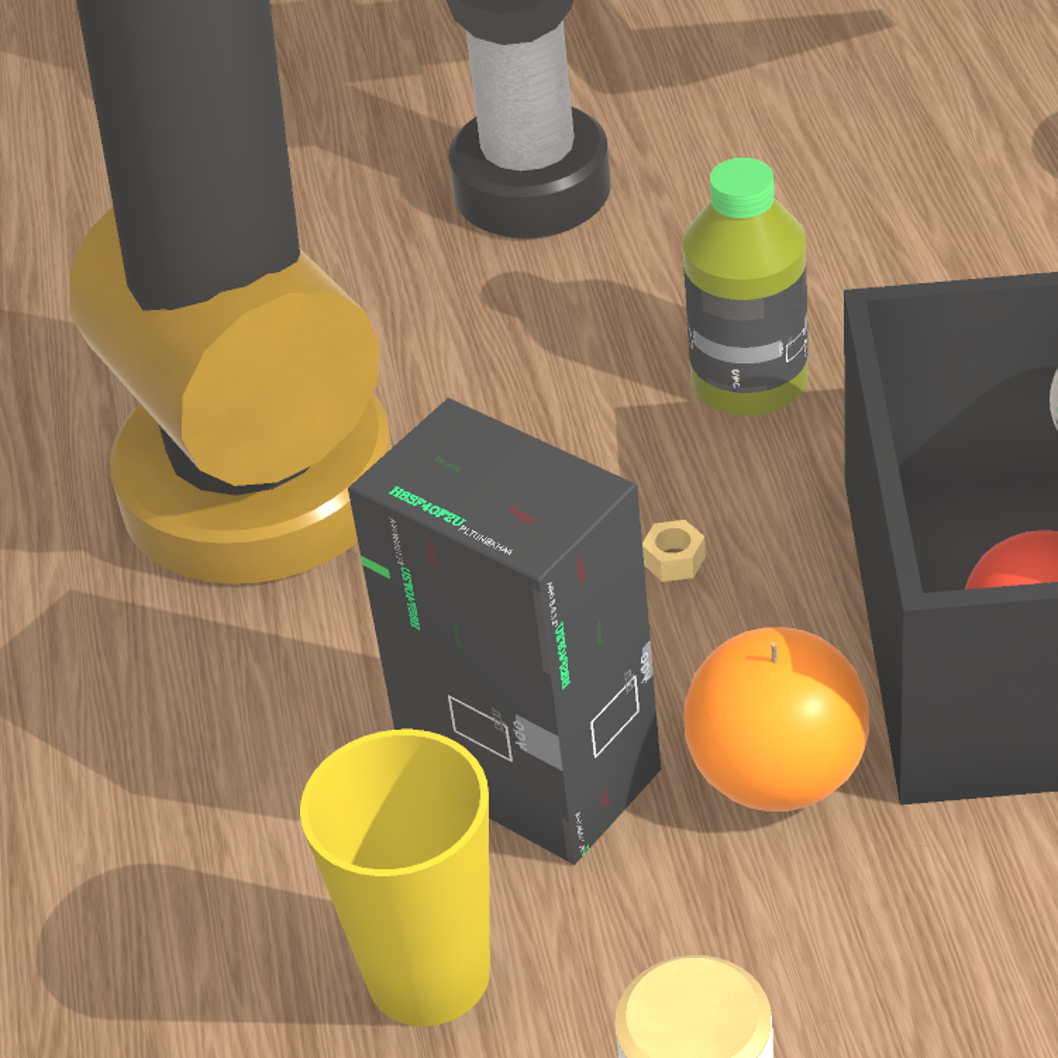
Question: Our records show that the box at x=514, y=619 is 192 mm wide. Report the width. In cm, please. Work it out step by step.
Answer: True span ≈ 19.2 cm (from the question)
No estimate is needed, so the answer is 19.2 cm.
